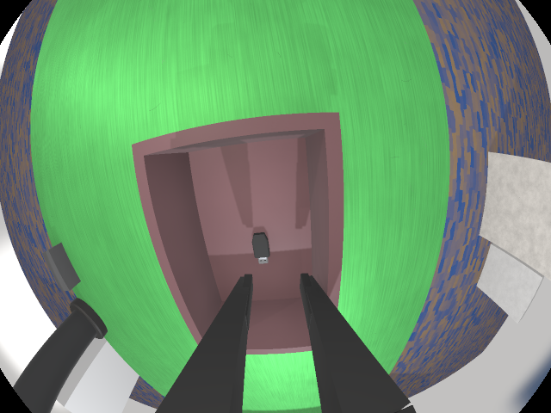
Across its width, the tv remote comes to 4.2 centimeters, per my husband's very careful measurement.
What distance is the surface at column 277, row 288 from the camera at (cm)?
17.7
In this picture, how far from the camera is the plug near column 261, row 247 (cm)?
15.8
